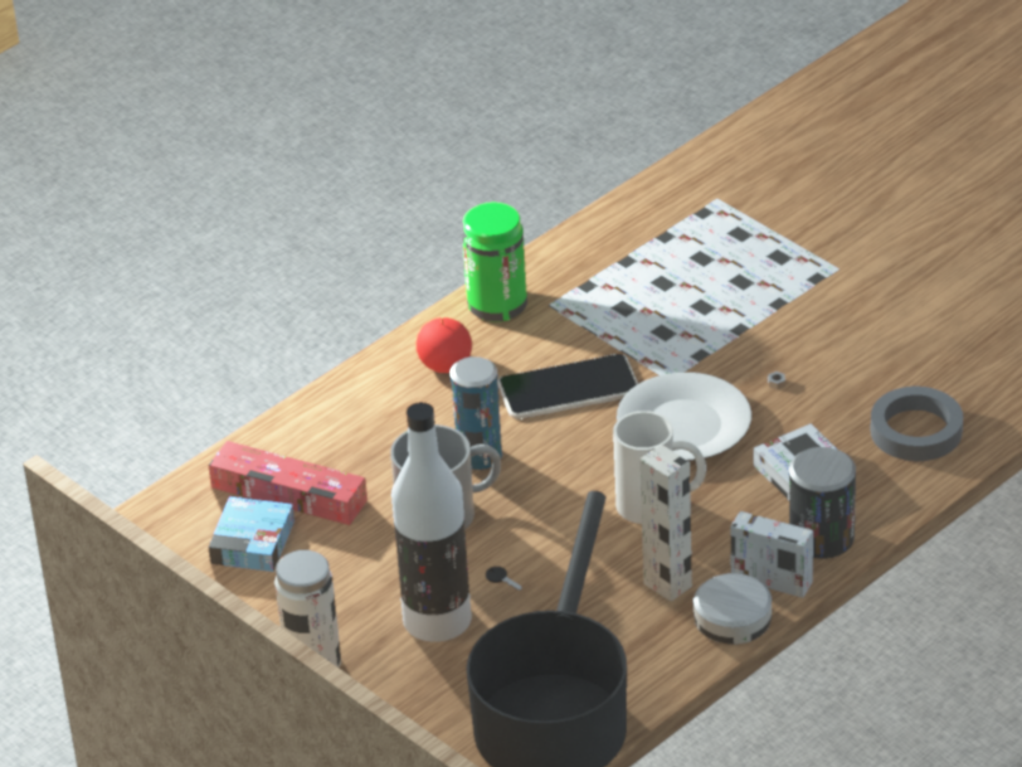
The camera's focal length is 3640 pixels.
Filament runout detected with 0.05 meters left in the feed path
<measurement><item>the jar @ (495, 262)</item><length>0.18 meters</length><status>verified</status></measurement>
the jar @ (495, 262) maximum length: 0.18 meters
